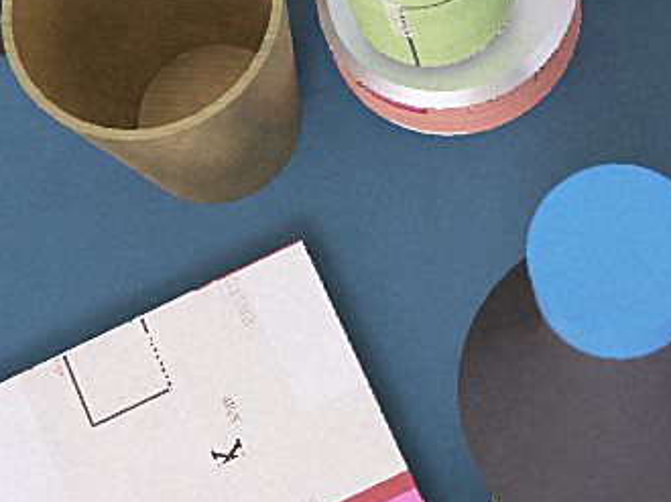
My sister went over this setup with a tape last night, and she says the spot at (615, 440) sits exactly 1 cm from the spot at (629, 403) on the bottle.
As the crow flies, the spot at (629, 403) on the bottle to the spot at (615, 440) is 1 cm.
